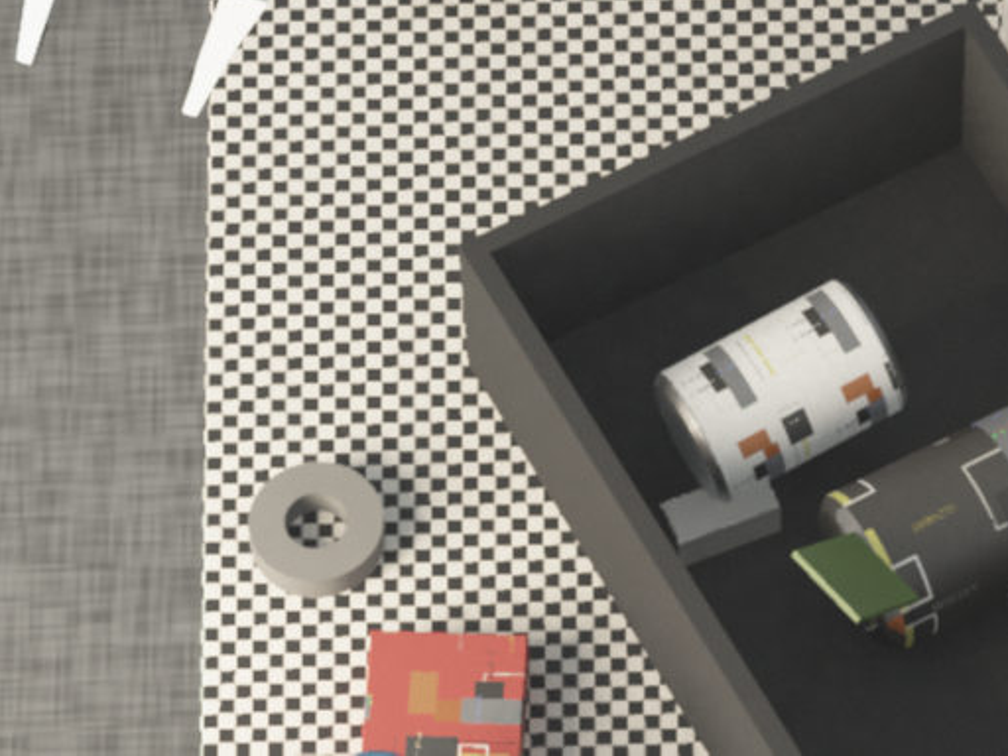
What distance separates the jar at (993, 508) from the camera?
About 3.7m.
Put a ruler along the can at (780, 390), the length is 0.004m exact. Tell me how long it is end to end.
0.004m can't be right. It looks like about 0.12m.
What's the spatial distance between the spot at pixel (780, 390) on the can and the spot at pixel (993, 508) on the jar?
About 0.12m.
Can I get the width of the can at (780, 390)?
About 0.07m.
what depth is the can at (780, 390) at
About 3.72m.
